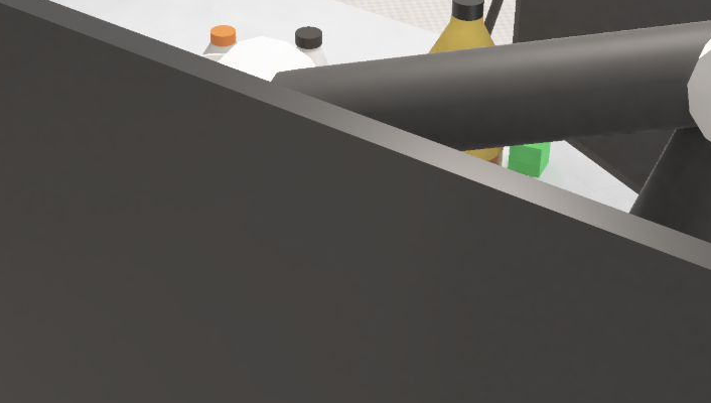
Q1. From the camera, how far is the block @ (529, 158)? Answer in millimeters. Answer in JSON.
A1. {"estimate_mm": 1723}

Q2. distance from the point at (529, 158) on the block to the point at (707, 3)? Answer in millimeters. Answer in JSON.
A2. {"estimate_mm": 426}

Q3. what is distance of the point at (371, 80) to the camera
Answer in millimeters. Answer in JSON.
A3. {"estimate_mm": 1022}

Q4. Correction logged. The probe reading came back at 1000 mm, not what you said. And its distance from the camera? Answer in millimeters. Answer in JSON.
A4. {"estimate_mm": 1000}

